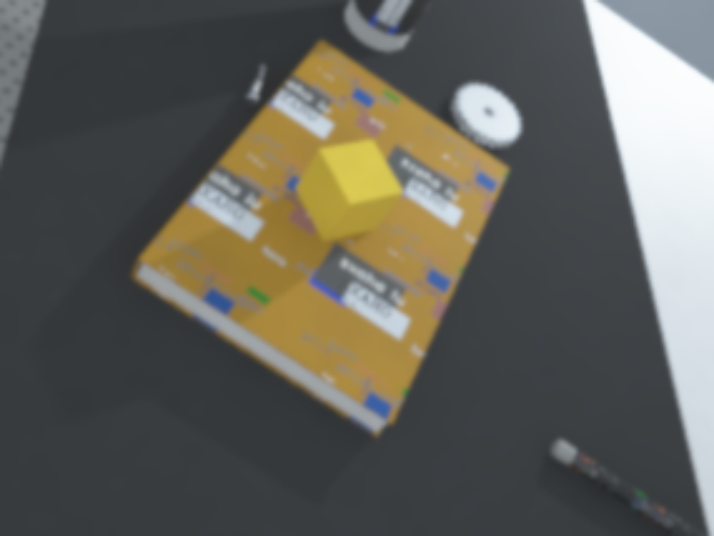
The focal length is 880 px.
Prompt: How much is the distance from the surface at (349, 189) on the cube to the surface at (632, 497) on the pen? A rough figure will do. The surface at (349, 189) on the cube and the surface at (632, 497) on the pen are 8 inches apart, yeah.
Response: 8 inches.

